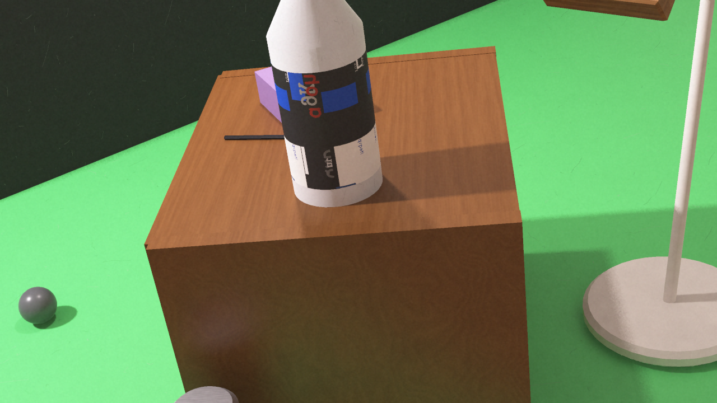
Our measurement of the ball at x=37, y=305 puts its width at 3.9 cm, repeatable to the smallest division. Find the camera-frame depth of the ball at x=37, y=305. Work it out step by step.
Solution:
Physical size ≈ 3.9 cm (as stated)
Edge pixels: (18, 305), (56, 305)
Apparent size = 56 − 18 = 38 px
Focal length ≈ 1000 px
Depth = focal length × physical size ÷ apparent size = 1000 × 3.9 ÷ 38 = 102.6 cm
